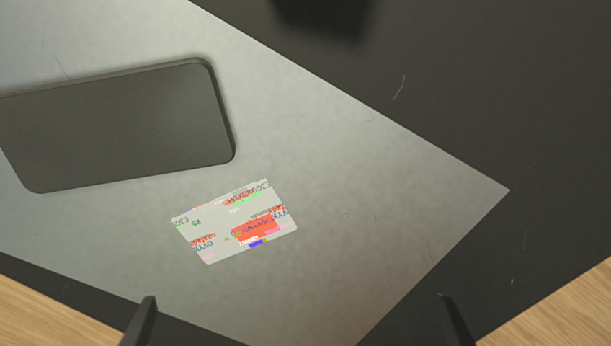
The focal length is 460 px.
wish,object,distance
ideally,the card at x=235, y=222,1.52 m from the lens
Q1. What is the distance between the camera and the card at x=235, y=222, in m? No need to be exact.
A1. 0.36

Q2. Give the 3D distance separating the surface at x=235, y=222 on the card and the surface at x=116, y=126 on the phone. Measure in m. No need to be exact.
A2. 0.11

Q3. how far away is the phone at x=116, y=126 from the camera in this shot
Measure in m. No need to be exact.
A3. 0.31

